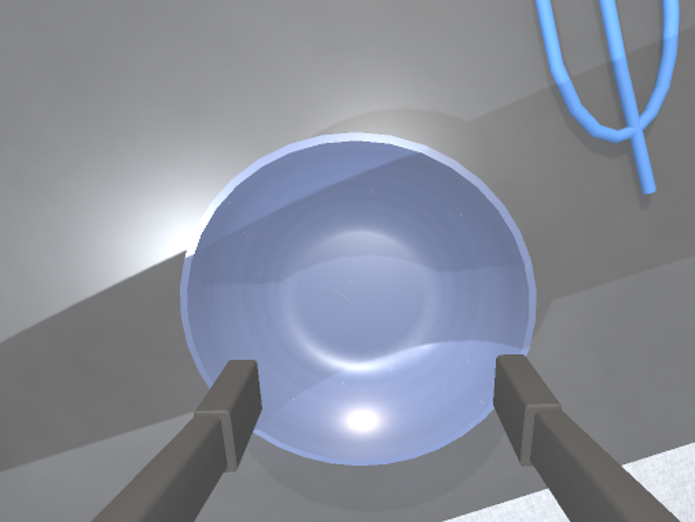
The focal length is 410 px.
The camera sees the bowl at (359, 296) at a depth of 20.9 cm.
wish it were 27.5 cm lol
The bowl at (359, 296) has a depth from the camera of 20.9 cm.
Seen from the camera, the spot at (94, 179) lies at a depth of 20.8 cm.
